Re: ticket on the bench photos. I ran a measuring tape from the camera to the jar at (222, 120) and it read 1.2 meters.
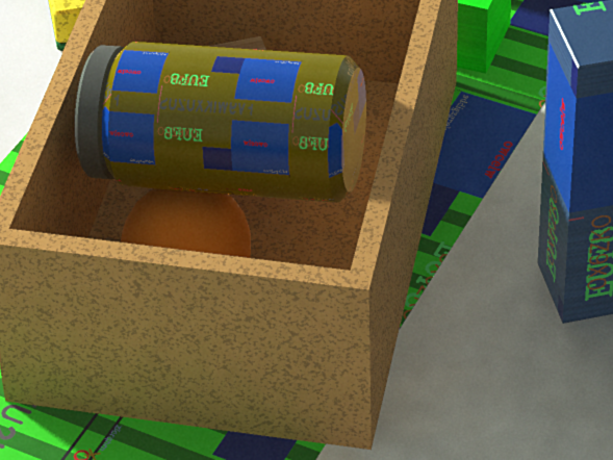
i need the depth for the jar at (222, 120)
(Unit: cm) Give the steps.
Depth = 120.0 cm (from the question)
Answer: 120.0 cm
